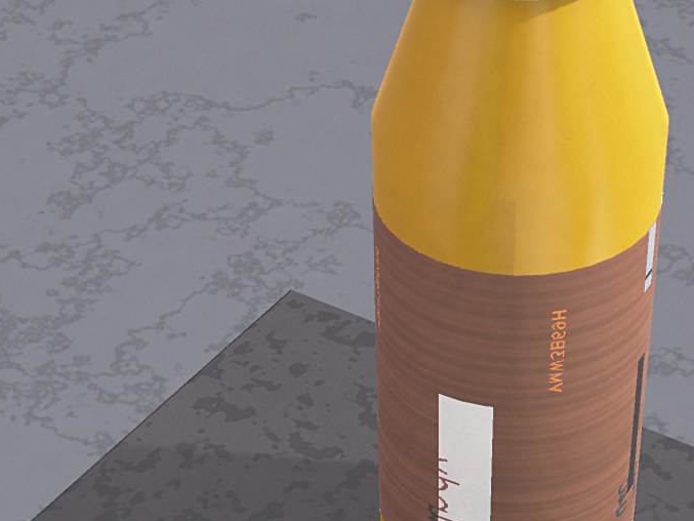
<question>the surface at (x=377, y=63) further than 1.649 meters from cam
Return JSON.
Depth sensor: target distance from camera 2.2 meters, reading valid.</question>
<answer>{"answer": true}</answer>
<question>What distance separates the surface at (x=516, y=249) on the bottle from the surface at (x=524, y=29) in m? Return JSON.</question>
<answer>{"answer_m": 0.032}</answer>
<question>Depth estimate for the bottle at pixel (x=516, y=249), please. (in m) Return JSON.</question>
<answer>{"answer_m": 0.268}</answer>
